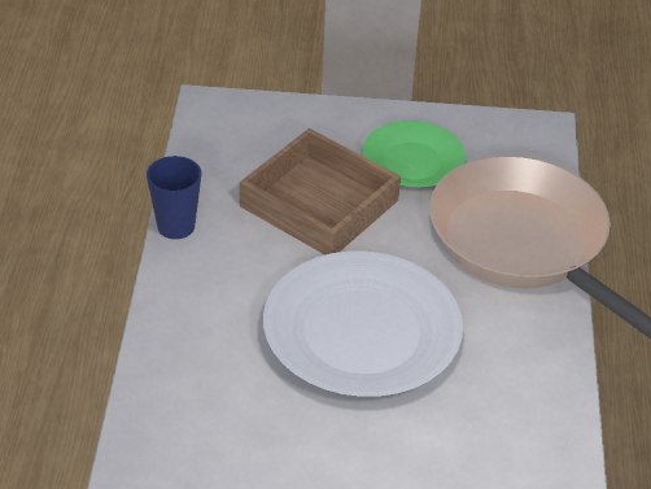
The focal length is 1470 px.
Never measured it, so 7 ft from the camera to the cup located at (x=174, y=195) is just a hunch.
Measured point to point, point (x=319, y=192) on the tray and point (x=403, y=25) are 4 ft apart.
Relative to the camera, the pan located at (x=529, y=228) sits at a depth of 7 ft.
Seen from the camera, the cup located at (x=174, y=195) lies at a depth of 6 ft.
